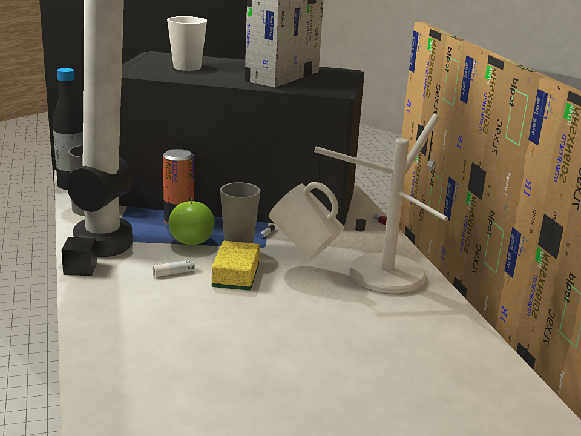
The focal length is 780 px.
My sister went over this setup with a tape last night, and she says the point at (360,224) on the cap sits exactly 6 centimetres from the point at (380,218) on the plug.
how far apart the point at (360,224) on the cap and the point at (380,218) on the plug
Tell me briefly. Straight line: 6 centimetres.
